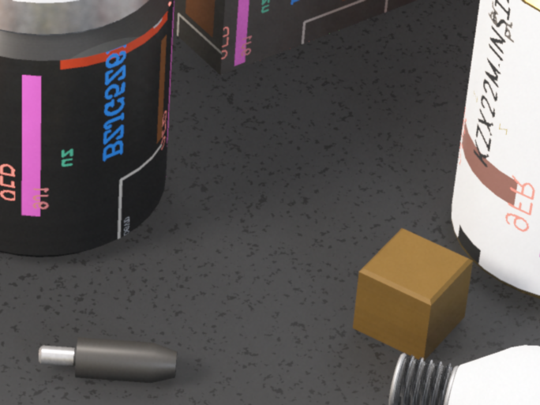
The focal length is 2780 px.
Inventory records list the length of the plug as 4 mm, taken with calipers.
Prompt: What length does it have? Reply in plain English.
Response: 4 mm can't be right. It looks like about 4 cm.

